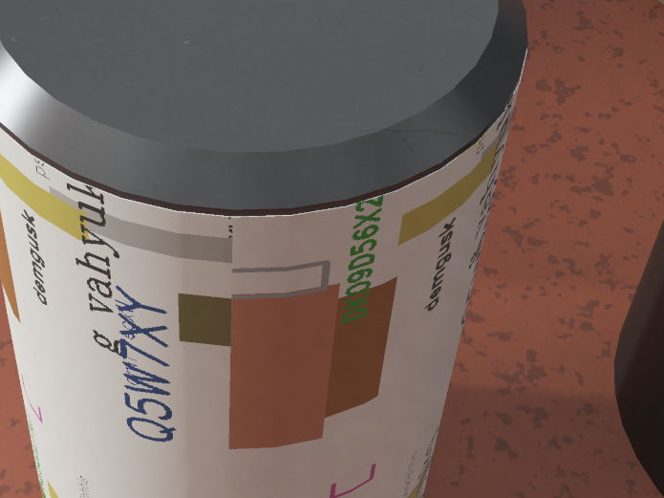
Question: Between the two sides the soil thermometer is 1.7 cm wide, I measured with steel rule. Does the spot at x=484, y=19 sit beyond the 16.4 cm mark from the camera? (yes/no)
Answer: no

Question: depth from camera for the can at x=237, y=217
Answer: 12.7 cm

